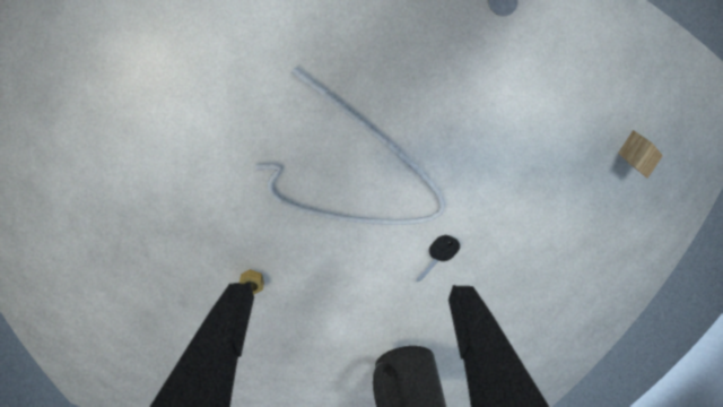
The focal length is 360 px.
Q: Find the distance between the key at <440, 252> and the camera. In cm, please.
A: roughly 29.3 centimetres
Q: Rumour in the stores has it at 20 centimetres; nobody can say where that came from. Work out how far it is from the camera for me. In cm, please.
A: roughly 29.3 centimetres
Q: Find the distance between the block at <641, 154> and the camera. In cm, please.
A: roughly 23.1 centimetres
